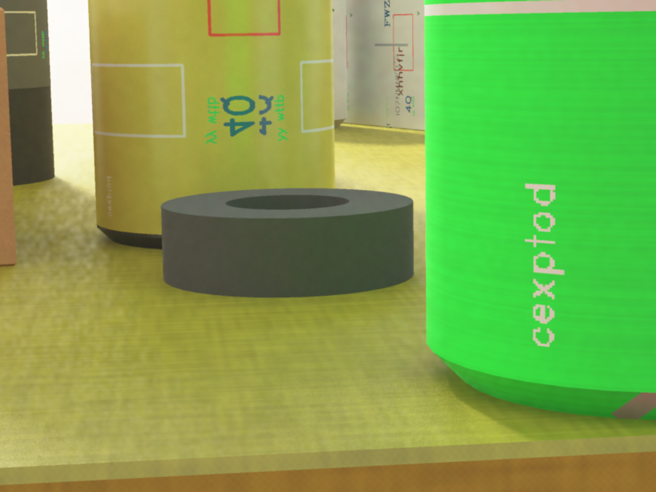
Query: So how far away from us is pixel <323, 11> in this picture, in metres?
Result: Approx. 0.43 metres
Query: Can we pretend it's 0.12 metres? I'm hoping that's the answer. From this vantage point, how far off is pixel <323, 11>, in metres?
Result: Approx. 0.43 metres
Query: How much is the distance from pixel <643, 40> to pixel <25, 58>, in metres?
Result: Approx. 0.427 metres
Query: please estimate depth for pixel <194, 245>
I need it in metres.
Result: Approx. 0.352 metres
